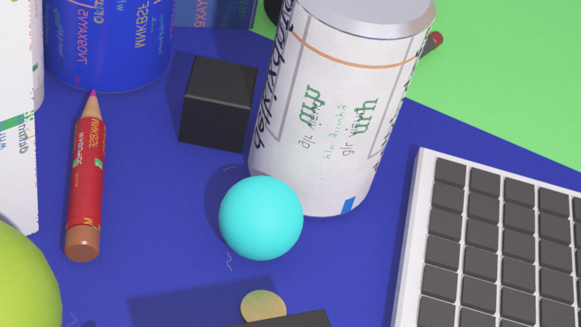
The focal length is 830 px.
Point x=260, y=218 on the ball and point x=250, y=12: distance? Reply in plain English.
My estimate is 18.5 cm.
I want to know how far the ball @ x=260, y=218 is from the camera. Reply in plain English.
Roughly 36.9 cm from the viewpoint.
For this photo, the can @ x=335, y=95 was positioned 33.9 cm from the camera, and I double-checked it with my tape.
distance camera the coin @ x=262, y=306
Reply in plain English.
35.5 cm from the camera.
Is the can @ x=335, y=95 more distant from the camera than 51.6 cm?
no
